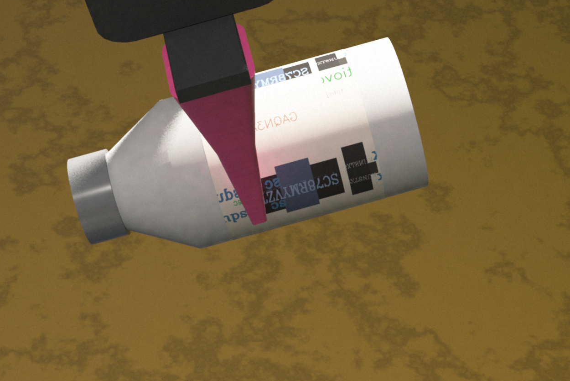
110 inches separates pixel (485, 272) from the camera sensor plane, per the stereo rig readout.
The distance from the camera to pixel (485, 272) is 110 inches.
